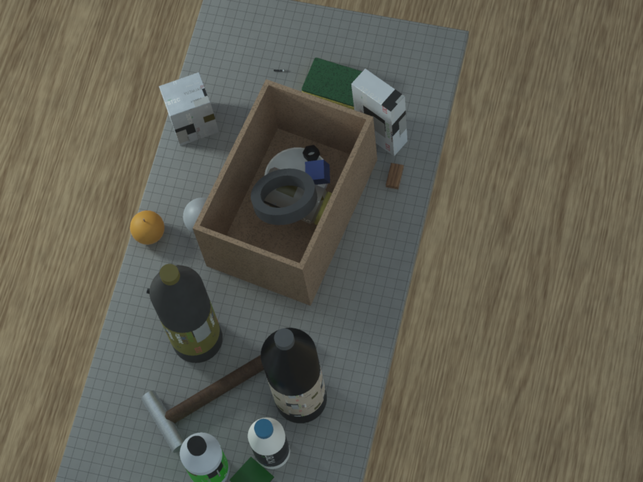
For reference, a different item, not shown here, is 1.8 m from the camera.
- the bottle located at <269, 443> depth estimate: 2.65 m.
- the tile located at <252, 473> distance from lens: 2.75 m.
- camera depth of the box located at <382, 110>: 2.82 m.
